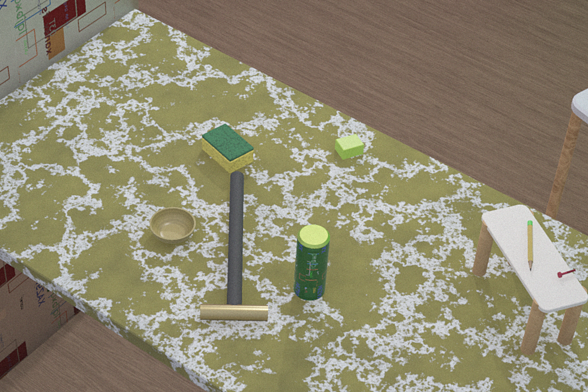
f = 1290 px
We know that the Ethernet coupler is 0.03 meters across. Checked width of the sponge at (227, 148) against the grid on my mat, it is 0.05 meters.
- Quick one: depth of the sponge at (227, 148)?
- 1.79 meters
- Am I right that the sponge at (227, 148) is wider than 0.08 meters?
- no
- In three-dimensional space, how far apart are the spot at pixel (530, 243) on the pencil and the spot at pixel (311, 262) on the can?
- 0.27 meters
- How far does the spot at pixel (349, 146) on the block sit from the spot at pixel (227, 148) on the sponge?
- 0.17 meters
